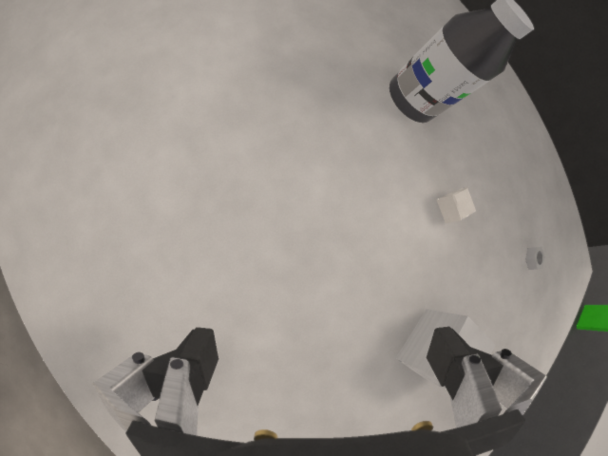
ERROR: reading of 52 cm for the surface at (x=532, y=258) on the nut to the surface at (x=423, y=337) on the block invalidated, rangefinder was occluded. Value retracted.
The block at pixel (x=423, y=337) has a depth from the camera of 18.7 cm.
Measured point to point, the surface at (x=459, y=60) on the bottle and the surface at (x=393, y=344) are 21.4 cm apart.
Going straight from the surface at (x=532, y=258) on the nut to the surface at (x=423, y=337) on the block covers 18.6 cm.
